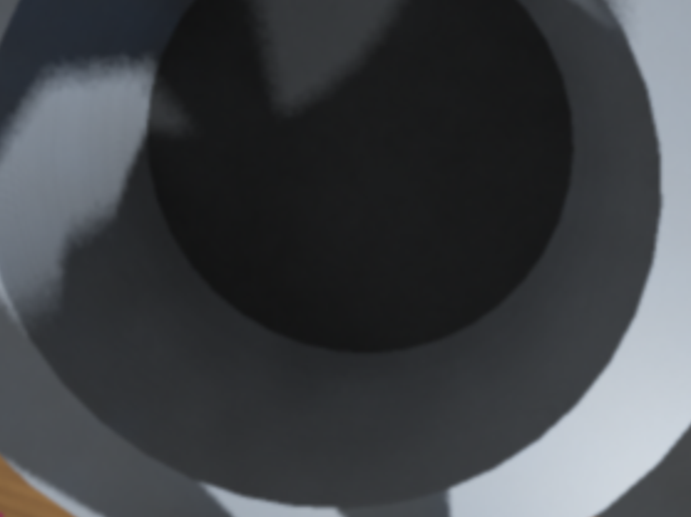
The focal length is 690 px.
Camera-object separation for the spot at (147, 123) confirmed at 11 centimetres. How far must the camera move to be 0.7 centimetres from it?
10.3 centimetres

